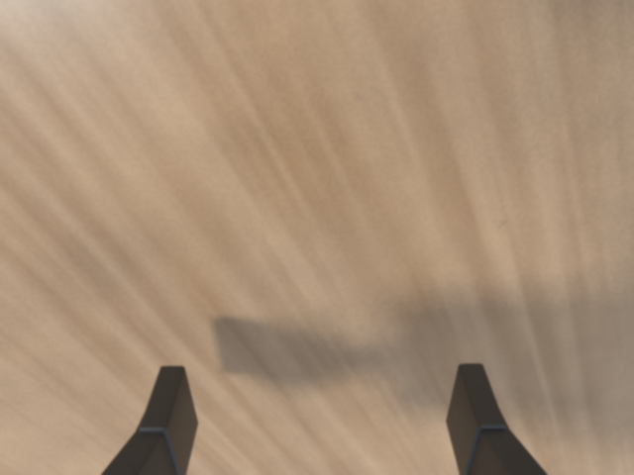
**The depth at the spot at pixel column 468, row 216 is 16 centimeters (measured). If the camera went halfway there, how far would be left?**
8 centimeters.

